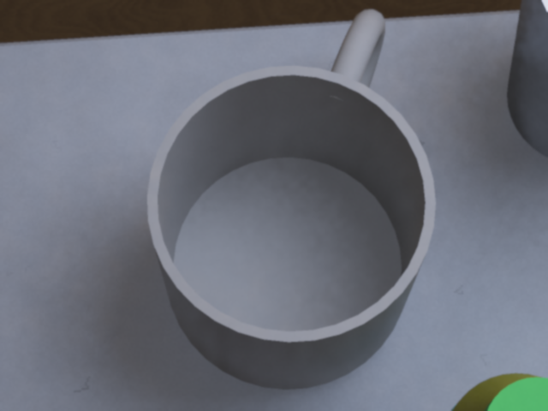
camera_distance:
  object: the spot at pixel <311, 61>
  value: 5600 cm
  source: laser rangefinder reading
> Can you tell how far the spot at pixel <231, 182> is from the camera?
about 50.7 cm
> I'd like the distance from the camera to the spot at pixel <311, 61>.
It looks closer to 52.5 cm, so I'd double-check that 5600 cm.
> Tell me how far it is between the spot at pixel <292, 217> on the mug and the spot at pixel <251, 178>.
about 2 cm
